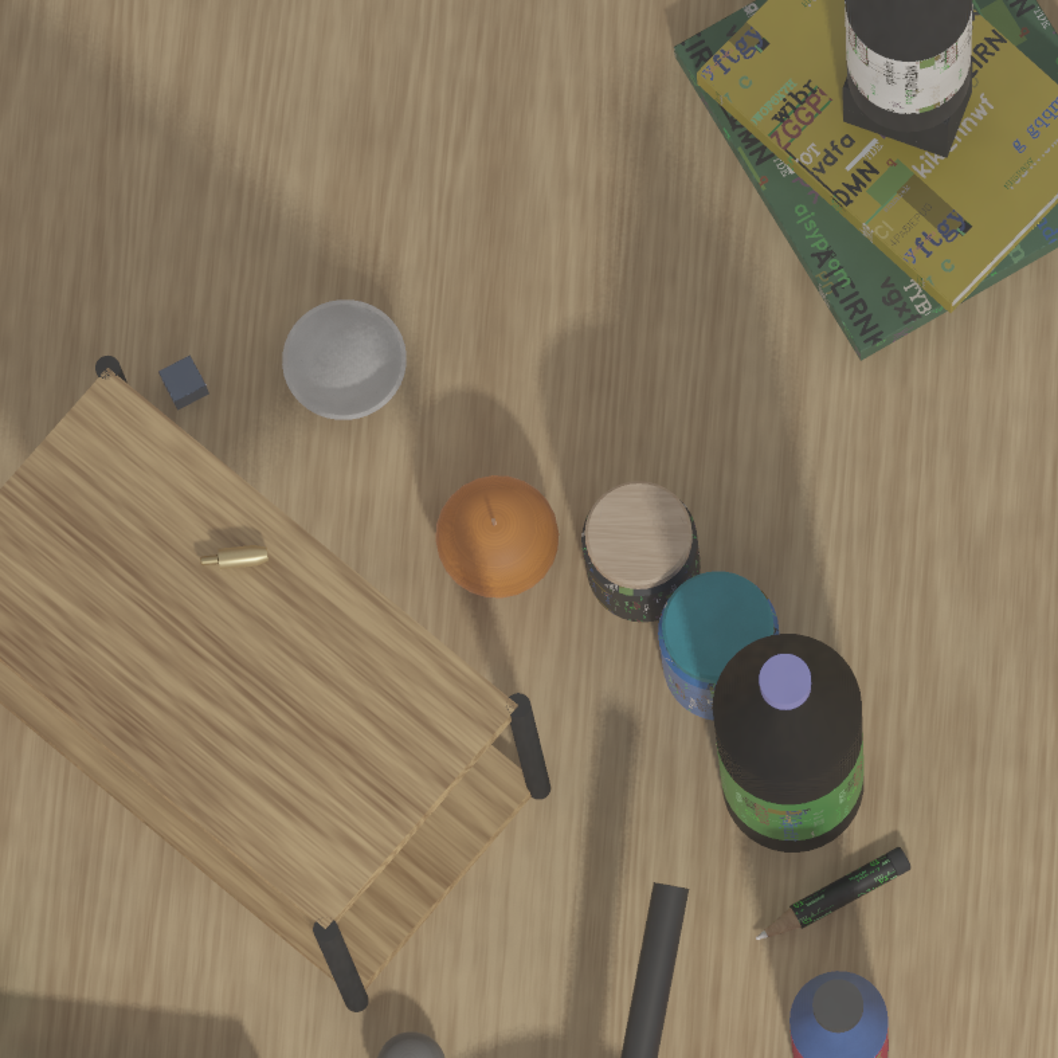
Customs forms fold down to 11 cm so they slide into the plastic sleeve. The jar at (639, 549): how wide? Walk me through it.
Depth ≈ 456.0 cm
Edge pixels: (584, 561), (696, 542)
Size in pixels = sqrt((696 - 584)^2 + (561 - 542)^2) = 114 px
Focal length ≈ 7490 px
Actual size = depth * size in pixels / focal length = 456.0 * 114 / 7490 = 6.9 cm
